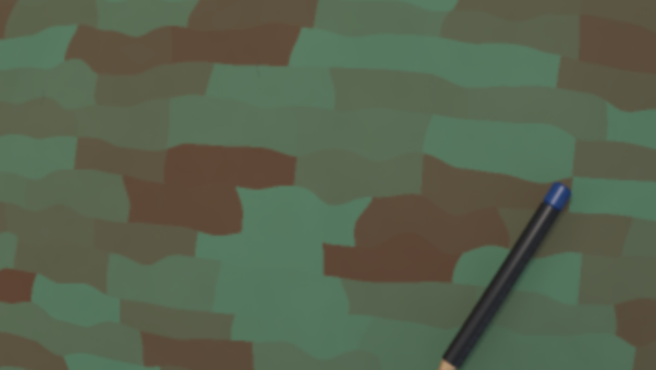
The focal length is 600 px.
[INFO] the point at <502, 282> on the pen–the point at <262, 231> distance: 99 mm
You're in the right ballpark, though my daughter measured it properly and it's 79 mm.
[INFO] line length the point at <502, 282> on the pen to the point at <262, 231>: 79 mm
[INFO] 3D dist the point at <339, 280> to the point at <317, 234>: 16 mm
